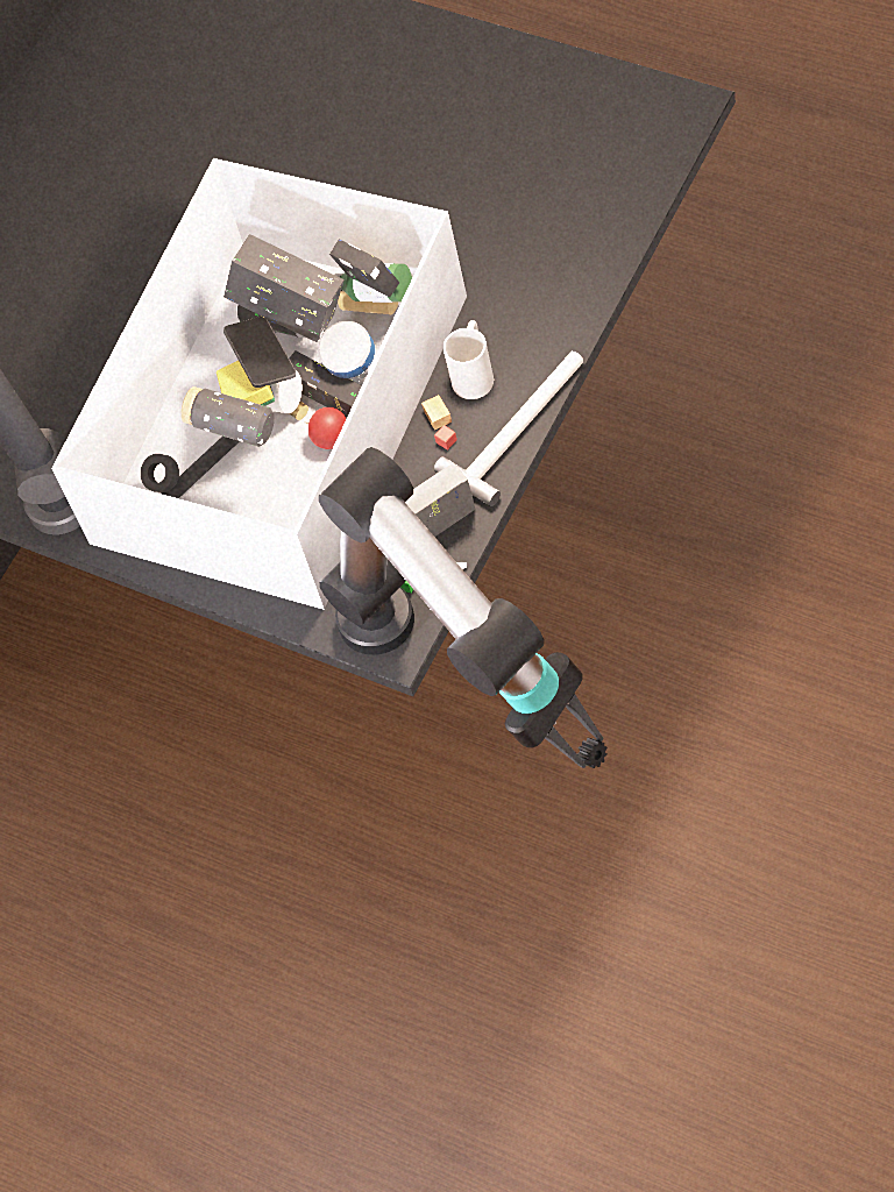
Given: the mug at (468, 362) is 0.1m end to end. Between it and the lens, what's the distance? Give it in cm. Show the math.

Real size: about 10.0 cm, as given
Endpoints: (460, 328), (477, 397)
Size in pixels = sqrt((477 - 460)^2 + (397 - 328)^2) = 71 px
Focal length: about 2630 px
Distance from the camera = focal length * real size / size in pixels = 2630 * 10.0 / 71 = 370.4 cm
